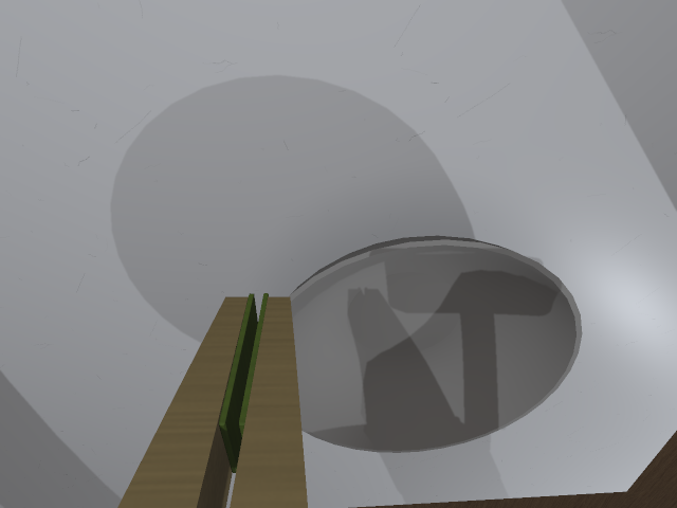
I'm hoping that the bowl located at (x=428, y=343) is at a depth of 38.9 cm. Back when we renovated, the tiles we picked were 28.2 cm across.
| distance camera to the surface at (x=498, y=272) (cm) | 22.8 |
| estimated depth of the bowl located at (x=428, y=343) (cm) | 28.5 |
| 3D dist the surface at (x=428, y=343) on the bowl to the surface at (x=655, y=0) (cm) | 22.4 |
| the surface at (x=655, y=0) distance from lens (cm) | 16.7 |
